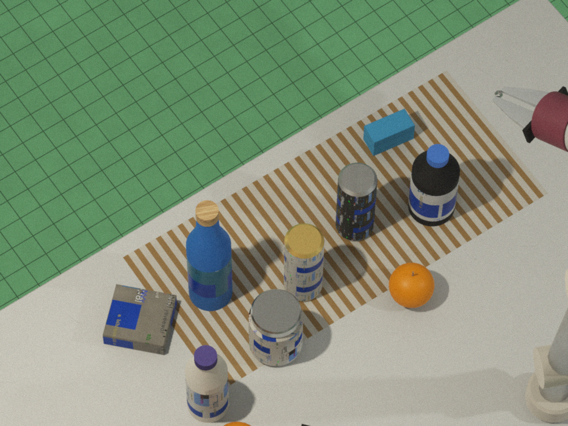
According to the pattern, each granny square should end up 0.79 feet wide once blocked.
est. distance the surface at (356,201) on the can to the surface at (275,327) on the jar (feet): 0.7
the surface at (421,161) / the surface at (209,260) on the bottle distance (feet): 1.1
